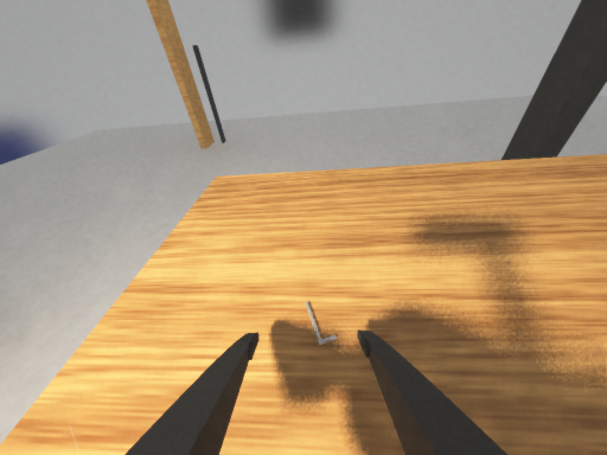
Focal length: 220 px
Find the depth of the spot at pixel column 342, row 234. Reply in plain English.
The distance between the lens and the spot at pixel column 342, row 234 is 255 mm.
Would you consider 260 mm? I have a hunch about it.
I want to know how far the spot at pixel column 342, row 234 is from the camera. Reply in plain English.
The spot at pixel column 342, row 234 sits 255 mm from the camera.
